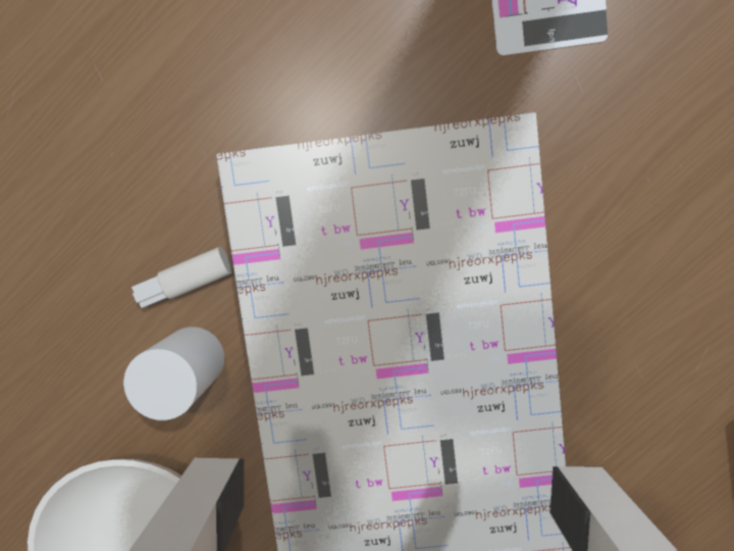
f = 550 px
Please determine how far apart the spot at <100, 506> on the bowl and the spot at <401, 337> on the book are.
Around 19.3 cm.
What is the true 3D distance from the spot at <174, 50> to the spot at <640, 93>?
Around 23.3 cm.
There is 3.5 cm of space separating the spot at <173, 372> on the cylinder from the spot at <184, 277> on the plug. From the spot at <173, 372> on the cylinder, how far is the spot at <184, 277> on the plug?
3.5 cm.
